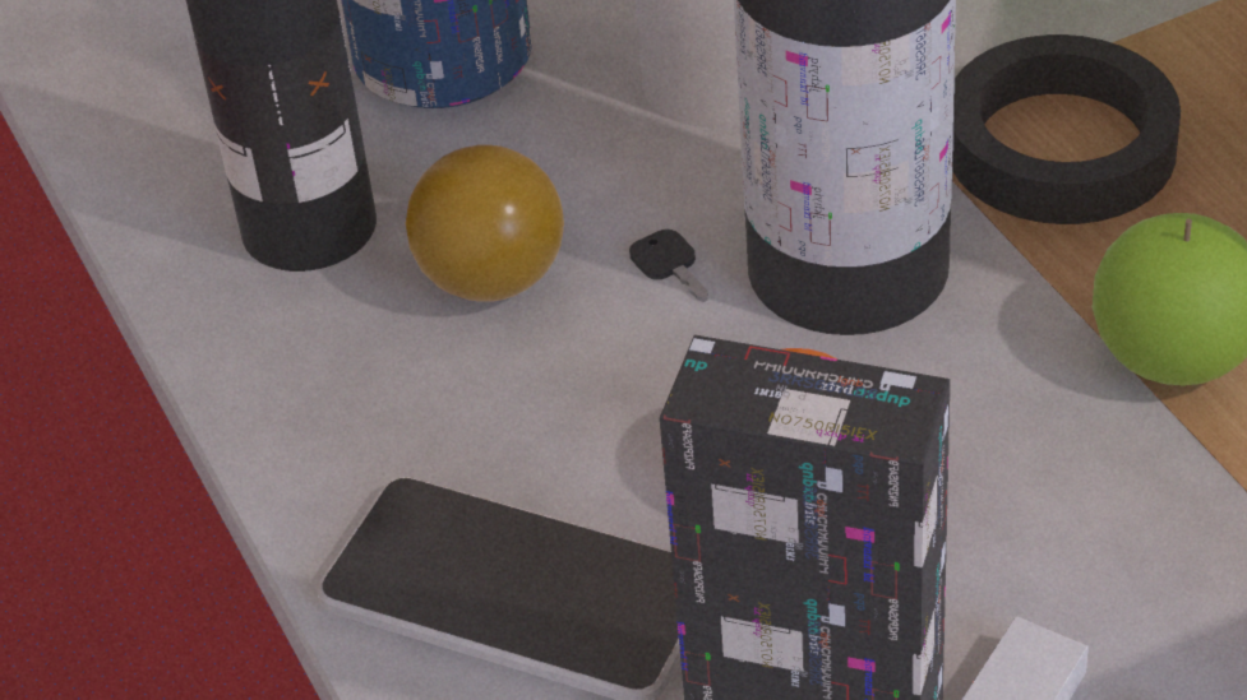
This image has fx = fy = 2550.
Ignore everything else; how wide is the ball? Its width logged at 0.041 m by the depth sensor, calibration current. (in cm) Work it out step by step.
True span = 4.1 cm (from the question)
There's nothing to calculate: the width is 4.1 cm.
